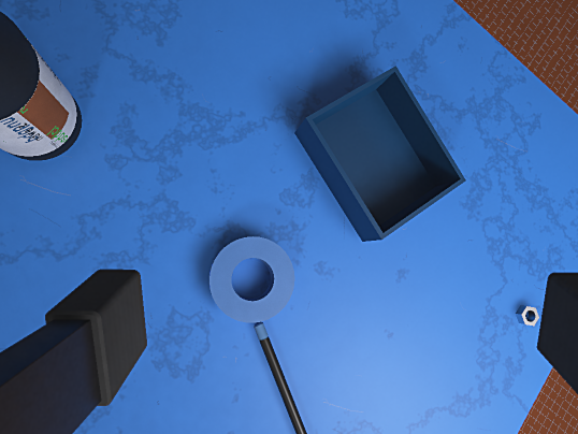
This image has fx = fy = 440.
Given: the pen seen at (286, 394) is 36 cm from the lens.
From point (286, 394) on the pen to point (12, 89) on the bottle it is 28 cm.
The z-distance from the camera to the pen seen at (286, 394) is 36 cm.
